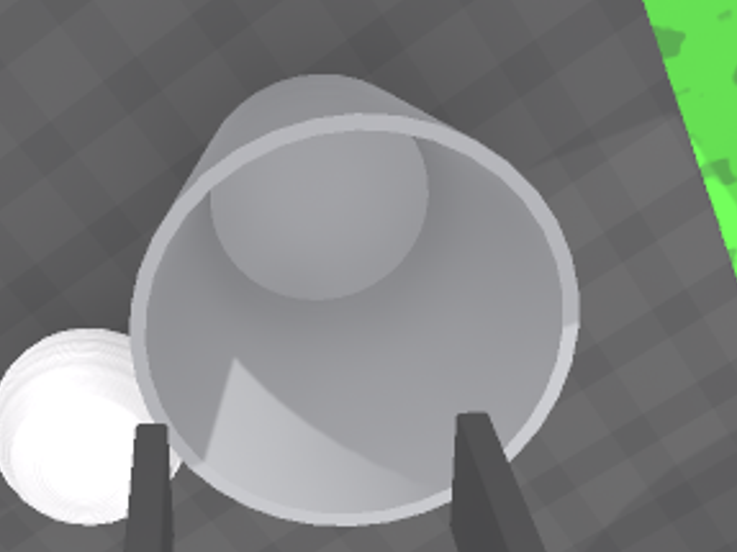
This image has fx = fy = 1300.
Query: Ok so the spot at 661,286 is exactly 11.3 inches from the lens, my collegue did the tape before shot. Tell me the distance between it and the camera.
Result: 11.3 inches
